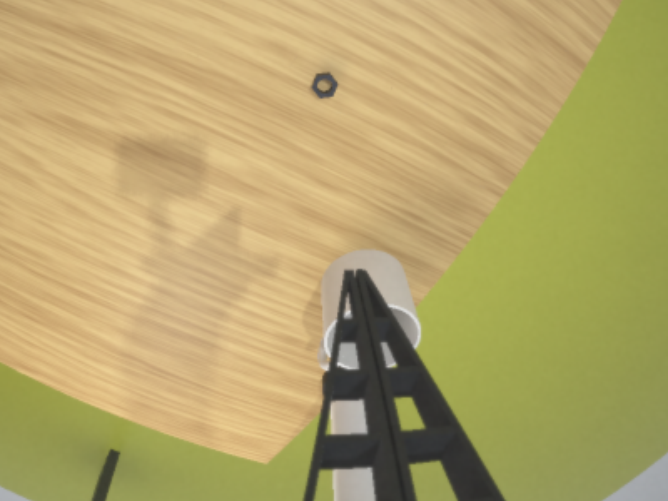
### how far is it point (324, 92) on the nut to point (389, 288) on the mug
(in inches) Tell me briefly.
Just about 7.2 in.

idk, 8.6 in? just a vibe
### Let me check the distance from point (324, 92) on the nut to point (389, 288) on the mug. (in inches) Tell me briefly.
About 7.2 in apart.

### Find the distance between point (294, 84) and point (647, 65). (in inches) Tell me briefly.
Roughly 60.8 in in a straight line.

